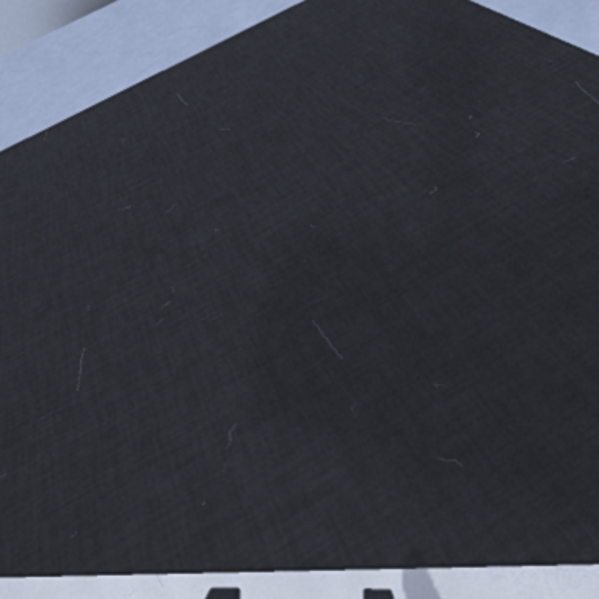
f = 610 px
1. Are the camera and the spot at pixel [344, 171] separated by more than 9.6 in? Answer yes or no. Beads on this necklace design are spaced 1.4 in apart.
yes
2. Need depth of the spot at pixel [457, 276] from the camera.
It's 10.2 in away.
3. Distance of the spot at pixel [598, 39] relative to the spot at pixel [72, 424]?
My estimate is 85.5 in.
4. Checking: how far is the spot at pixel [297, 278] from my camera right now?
Somewhere near 11.7 in.
